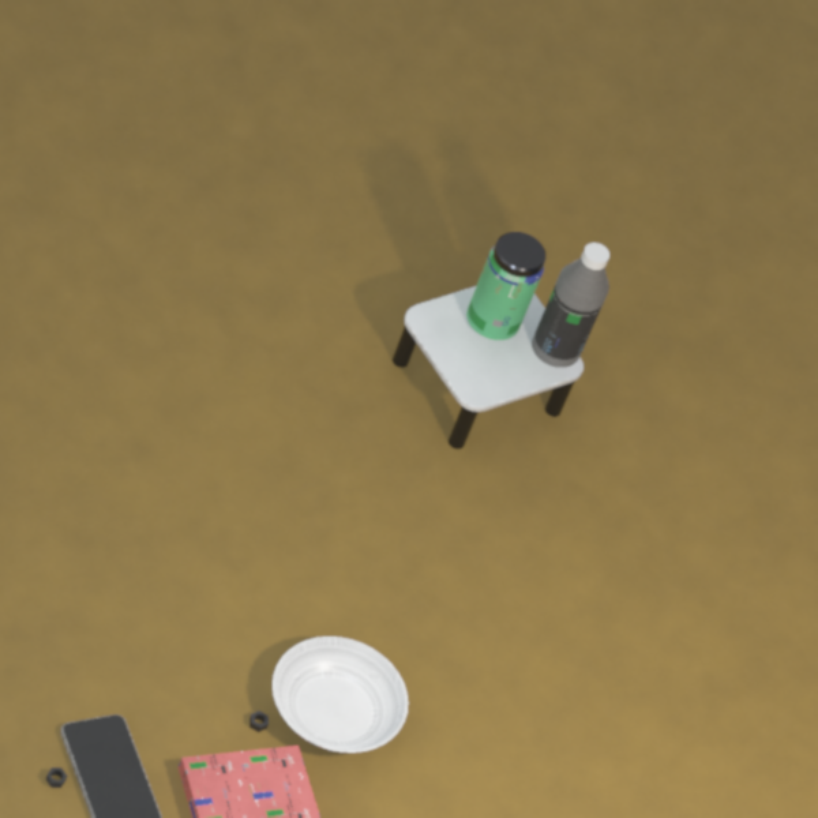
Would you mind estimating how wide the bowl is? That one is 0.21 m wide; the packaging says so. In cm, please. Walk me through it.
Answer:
Actual span = 21.0 cm (as stated)
Answer: 21.0 cm
